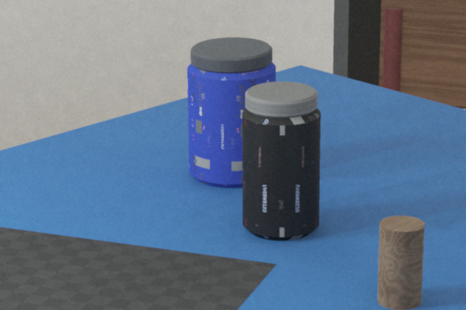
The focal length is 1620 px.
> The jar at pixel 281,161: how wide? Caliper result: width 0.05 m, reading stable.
In reality, the jar at pixel 281,161 is 0.05 m wide.
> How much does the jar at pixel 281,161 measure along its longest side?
The longest visible dimension of the jar at pixel 281,161 is 0.1 m.
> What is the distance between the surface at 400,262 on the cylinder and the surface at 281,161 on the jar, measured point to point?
The Euclidean distance from the surface at 400,262 on the cylinder to the surface at 281,161 on the jar measures 0.13 m.
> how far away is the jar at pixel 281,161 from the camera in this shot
Along the camera's viewing axis, the jar at pixel 281,161 is 1.05 m out.
